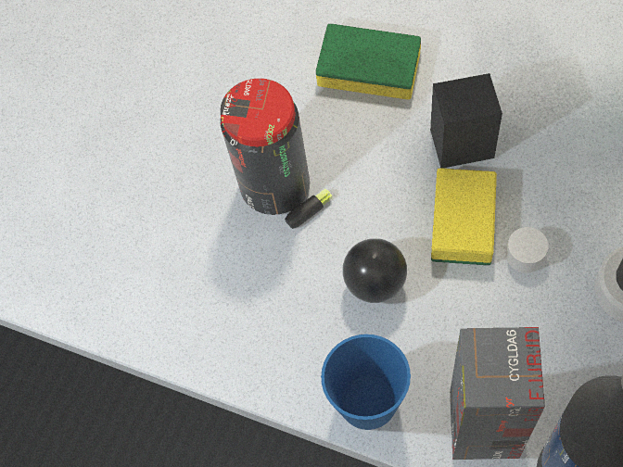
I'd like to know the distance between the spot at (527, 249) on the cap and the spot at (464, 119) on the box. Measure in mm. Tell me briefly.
~150 mm
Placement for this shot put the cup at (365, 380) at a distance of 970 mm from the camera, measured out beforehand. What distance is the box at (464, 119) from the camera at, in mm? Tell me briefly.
996 mm.
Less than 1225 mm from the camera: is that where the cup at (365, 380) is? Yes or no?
yes
